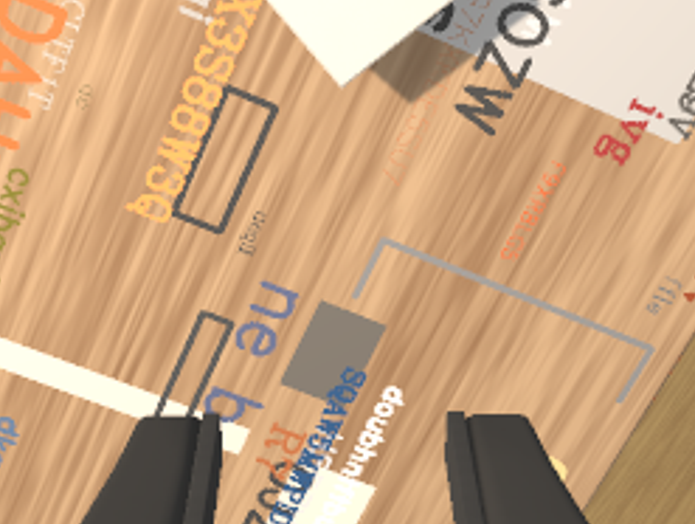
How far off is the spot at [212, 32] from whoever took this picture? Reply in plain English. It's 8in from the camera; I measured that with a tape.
Seen from the camera, the spot at [212, 32] lies at a depth of 8in.
